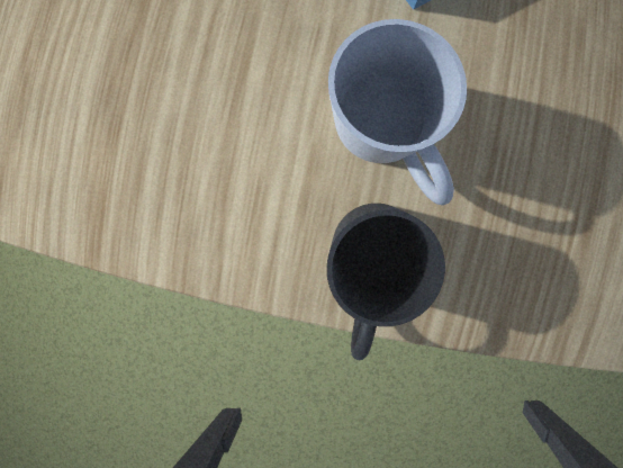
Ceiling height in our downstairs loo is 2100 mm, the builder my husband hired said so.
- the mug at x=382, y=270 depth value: 312 mm
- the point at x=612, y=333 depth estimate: 304 mm
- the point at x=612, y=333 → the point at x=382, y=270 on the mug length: 229 mm
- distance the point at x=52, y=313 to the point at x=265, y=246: 1232 mm
